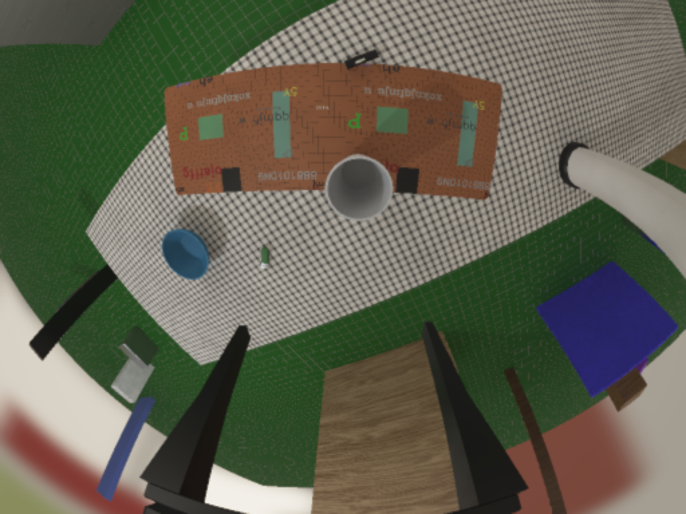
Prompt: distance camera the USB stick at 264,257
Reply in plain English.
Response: Looks like 0.48 meters.

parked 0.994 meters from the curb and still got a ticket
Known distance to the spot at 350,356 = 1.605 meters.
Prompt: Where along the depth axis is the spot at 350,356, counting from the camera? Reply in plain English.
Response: The depth is 1.605 meters.

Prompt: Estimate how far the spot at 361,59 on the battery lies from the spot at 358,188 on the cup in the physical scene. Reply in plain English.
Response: I get 0.2 meters.

